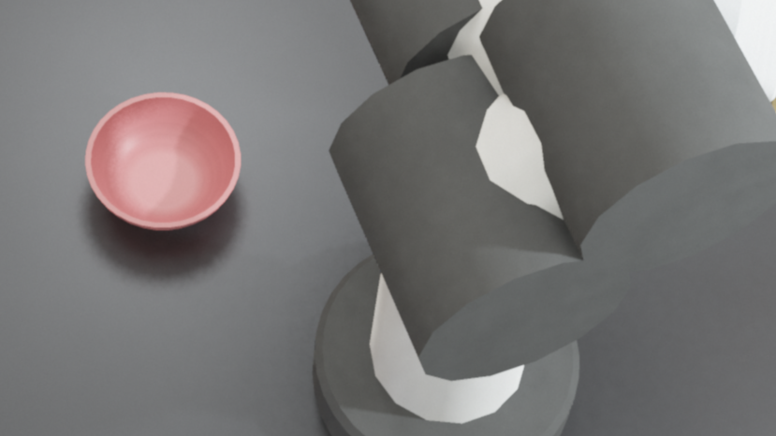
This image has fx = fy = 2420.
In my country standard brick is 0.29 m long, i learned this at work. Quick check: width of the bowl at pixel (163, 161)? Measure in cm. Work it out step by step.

Distance from the camera ≈ 139.0 cm
Opposite edges: (111, 211), (213, 109)
Size in the image = √((213 - 111)² + (211 - 109)²) = 144 px
Real size = distance from the camera × size in the image / focal length = 139.0 × 144 / 2420 = 8.3 cm
